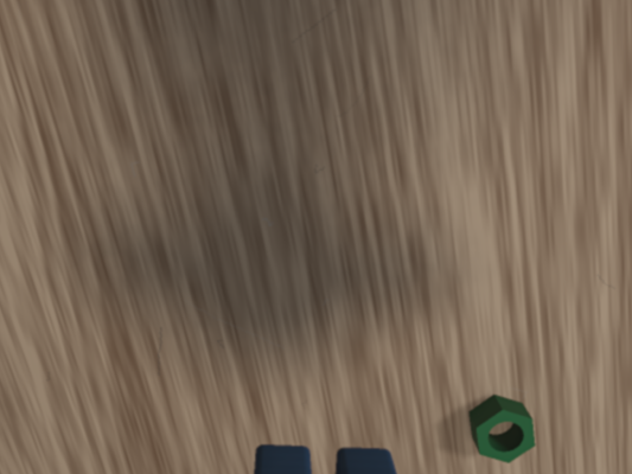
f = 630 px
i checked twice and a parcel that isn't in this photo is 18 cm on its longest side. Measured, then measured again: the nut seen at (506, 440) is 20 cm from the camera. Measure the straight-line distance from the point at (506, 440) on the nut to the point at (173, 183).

It comes to 12.9 cm.

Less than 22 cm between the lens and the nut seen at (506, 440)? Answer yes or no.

Yes.

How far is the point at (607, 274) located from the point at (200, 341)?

It comes to 12.1 cm.

